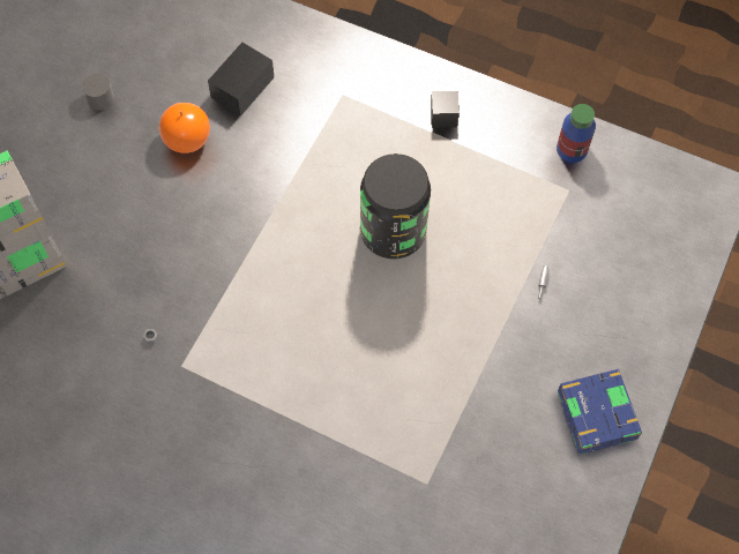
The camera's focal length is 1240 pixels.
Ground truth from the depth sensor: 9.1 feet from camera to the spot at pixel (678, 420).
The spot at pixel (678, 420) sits 9.1 feet from the camera.
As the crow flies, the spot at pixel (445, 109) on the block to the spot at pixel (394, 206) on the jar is 0.9 feet.
